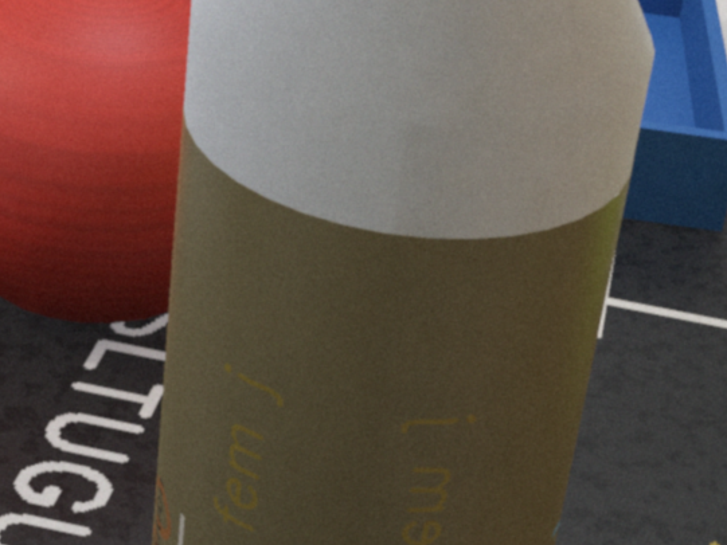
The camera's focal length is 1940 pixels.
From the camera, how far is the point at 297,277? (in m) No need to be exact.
About 0.24m from the camera.
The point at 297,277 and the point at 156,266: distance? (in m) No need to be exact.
0.12m
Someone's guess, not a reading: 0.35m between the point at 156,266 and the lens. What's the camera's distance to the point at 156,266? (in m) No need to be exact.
It's 0.36m away.
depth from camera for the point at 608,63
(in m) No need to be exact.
Around 0.24m.
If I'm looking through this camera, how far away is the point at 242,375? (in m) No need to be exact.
0.26m.
